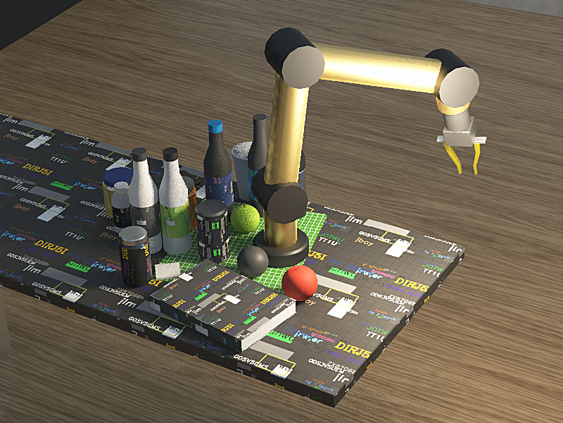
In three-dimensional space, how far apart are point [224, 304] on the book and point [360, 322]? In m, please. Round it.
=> The segment joining point [224, 304] on the book and point [360, 322] has a length of 0.3 m.
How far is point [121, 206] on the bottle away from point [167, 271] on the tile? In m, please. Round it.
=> Straight-line distance, point [121, 206] on the bottle to point [167, 271] on the tile: 0.2 m.
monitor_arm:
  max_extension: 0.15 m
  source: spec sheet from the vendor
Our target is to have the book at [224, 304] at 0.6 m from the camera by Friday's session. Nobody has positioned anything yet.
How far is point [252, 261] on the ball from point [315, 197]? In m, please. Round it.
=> Taking depth into account, point [252, 261] on the ball and point [315, 197] are 1.9 m apart.
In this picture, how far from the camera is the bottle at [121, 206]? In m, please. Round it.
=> The distance from the camera to the bottle at [121, 206] is 2.8 m.
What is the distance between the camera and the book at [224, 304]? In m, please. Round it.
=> The distance from the camera to the book at [224, 304] is 2.5 m.
